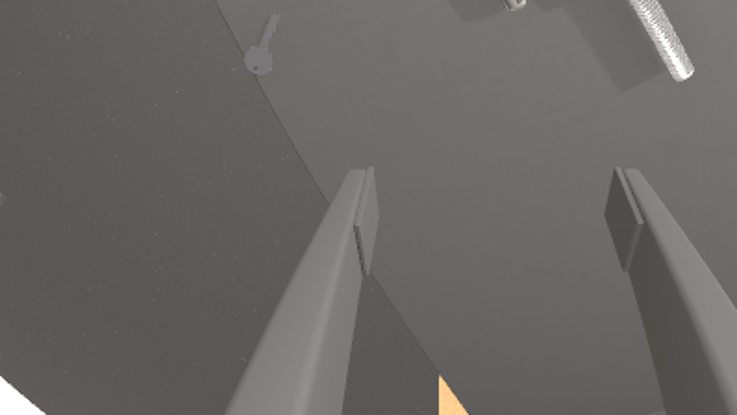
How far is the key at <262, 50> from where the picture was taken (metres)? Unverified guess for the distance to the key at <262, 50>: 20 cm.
0.398
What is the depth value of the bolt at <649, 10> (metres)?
0.309
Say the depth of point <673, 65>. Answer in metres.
0.332
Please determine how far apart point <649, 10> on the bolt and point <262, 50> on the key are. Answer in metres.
0.303
